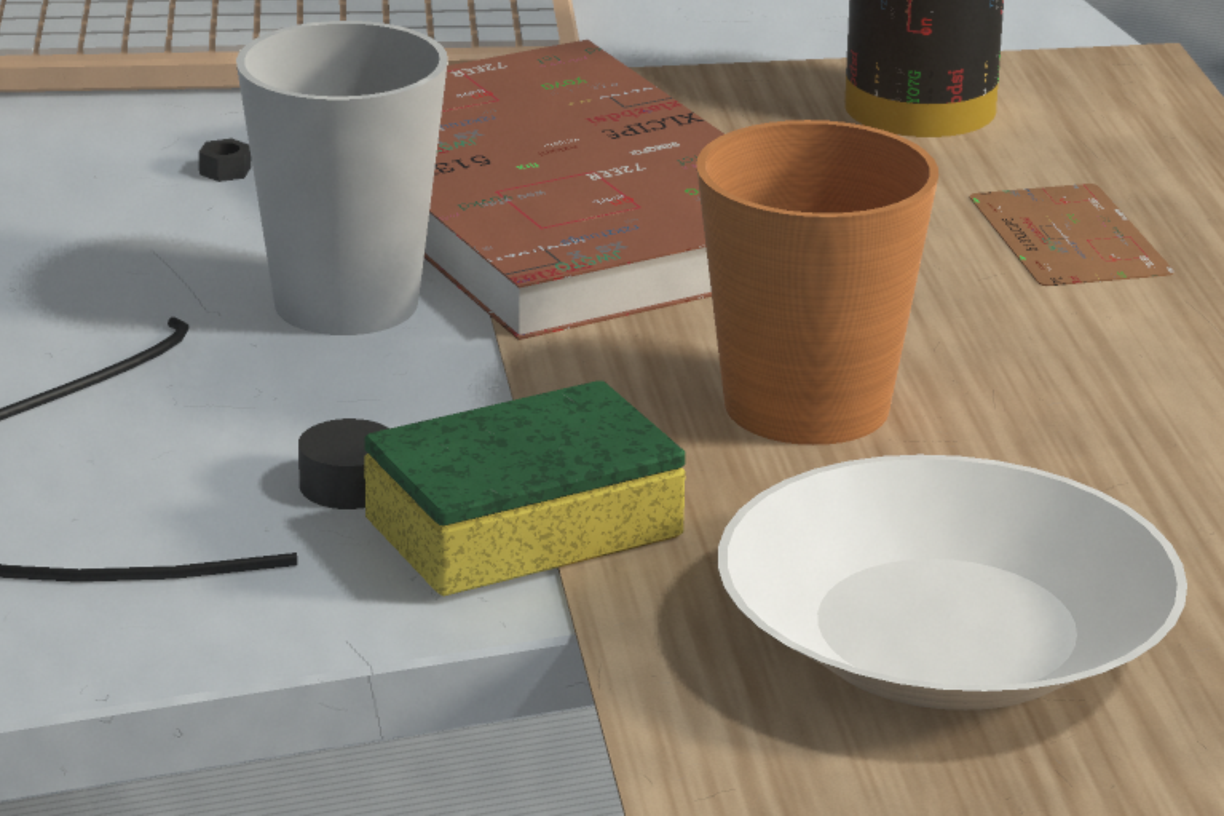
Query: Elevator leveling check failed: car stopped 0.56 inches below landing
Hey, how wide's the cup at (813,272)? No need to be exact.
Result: 3 inches.
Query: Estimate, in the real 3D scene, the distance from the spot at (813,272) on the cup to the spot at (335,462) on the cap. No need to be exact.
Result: 7 inches.
